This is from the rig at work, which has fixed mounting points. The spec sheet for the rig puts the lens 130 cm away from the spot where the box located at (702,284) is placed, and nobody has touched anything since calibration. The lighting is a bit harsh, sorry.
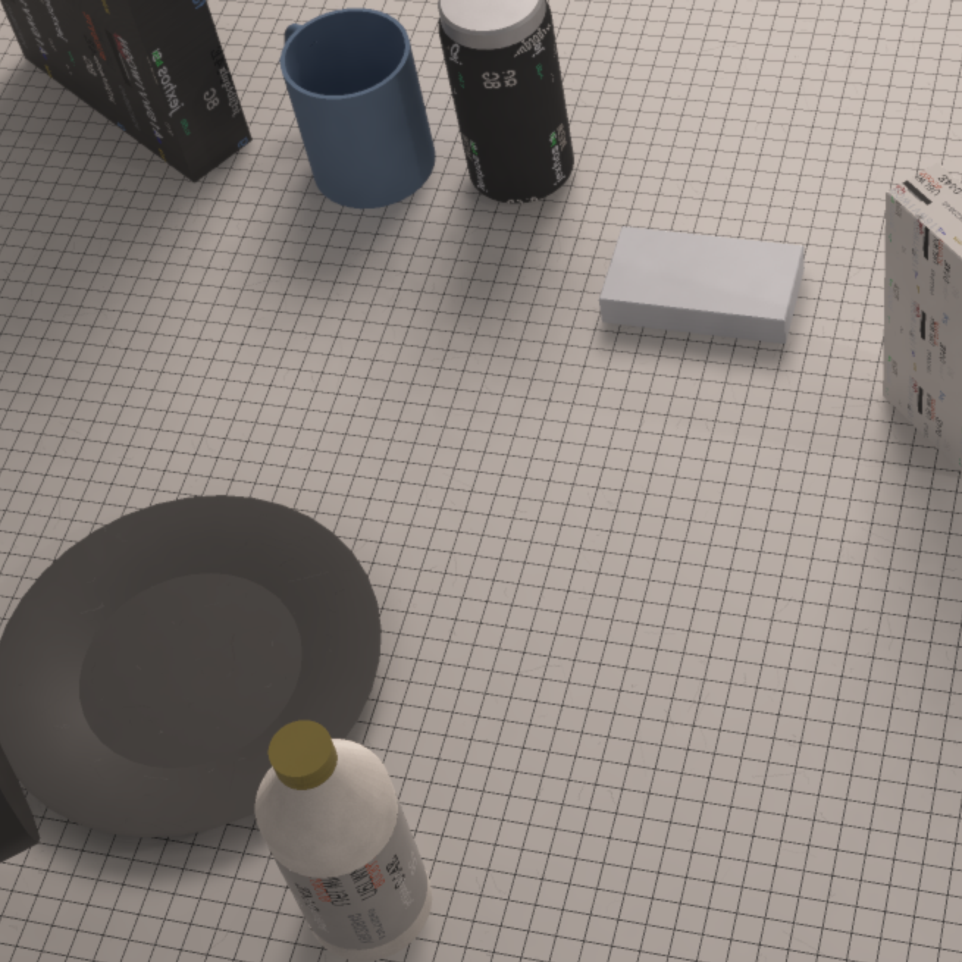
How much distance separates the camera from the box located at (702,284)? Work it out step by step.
Depth ≈ 130.0 cm (from the question)
There's nothing to calculate: the depth is 130.0 cm.
